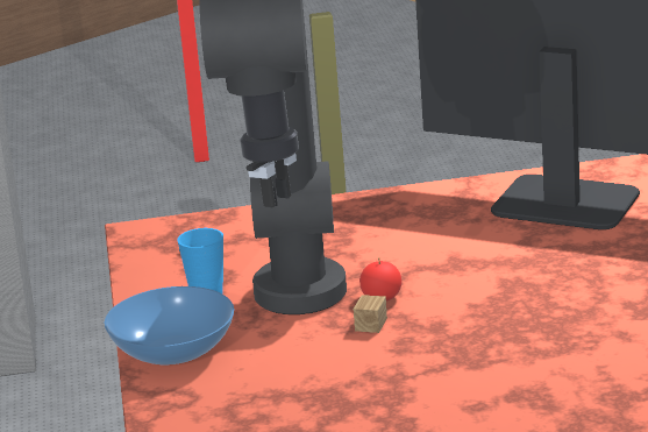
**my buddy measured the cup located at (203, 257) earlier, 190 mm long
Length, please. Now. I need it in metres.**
0.19 m

